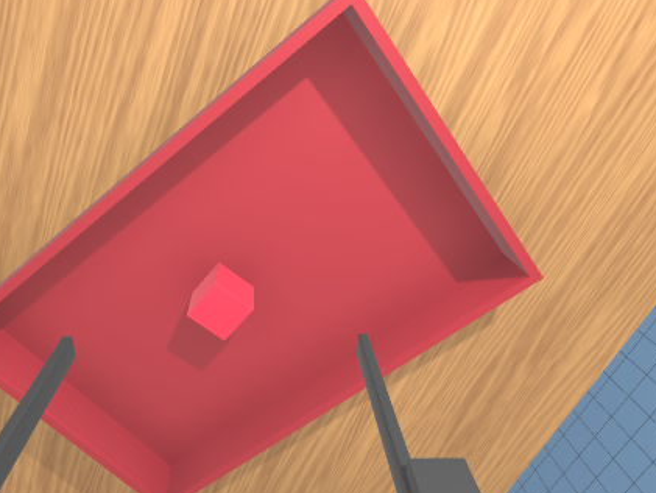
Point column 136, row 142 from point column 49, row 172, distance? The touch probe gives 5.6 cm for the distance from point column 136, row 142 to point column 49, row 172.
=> 5.6 cm
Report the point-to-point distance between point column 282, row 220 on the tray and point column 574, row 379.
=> about 25.4 cm
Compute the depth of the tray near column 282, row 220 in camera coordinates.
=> about 29.8 cm
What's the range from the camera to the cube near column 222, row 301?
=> about 28.2 cm
